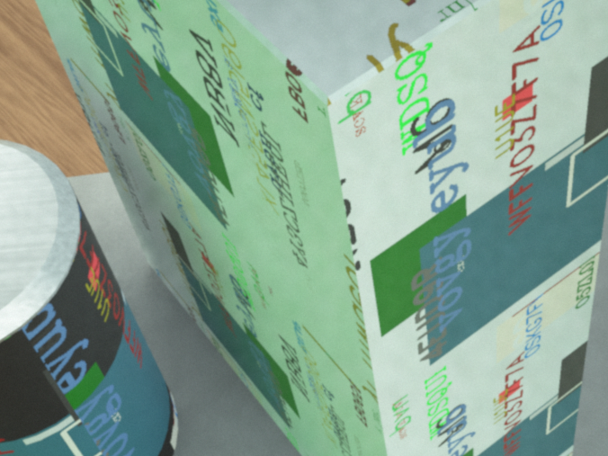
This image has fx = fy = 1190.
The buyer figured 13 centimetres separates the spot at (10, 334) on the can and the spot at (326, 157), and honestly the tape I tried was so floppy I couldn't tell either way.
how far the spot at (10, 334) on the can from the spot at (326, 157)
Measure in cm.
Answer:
12.1 centimetres
